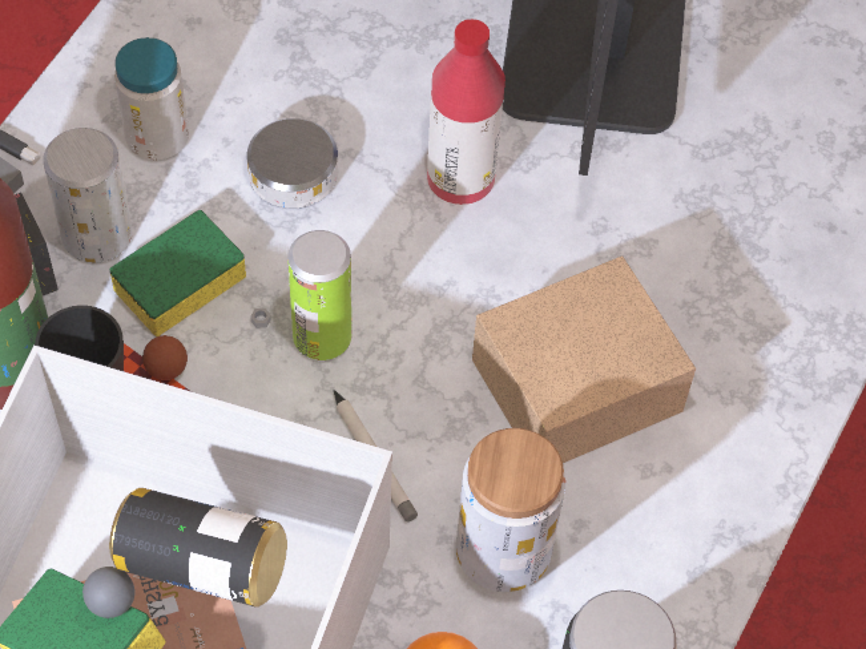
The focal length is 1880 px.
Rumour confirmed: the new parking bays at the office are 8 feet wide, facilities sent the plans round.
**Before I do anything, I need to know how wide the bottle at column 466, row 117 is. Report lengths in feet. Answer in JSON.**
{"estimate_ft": 0.2}

